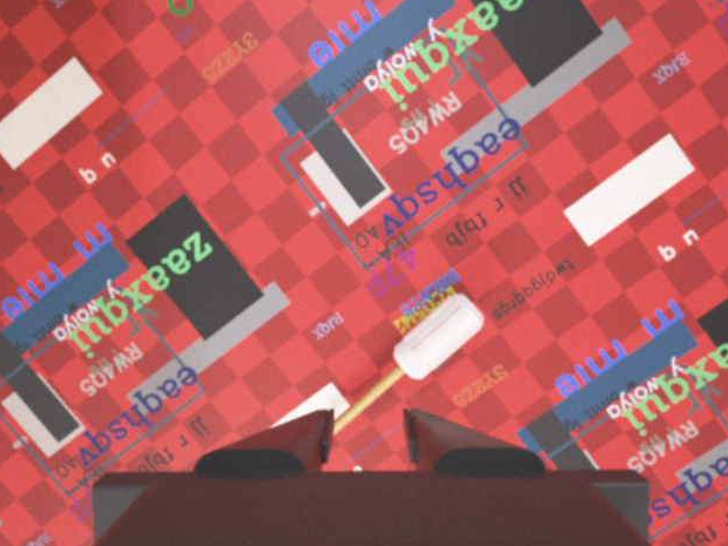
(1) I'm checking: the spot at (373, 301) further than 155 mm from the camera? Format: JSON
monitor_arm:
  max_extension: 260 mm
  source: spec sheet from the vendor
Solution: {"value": true}
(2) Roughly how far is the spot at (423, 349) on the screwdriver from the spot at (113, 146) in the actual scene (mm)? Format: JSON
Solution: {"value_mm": 195}
